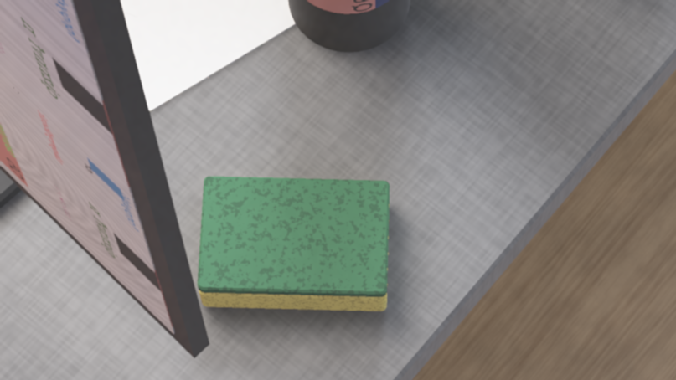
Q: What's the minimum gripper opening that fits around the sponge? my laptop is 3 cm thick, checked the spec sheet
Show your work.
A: Depth: about 87.7 cm
Opposite edges: (291, 308), (295, 178)
Span in the image = sqrt((295 - 291)^2 + (308 - 178)^2) = 130 px
Focal length: about 1920 px
Actual span = depth * span in the image / focal length = 87.7 * 130 / 1920 = 5.9 cm
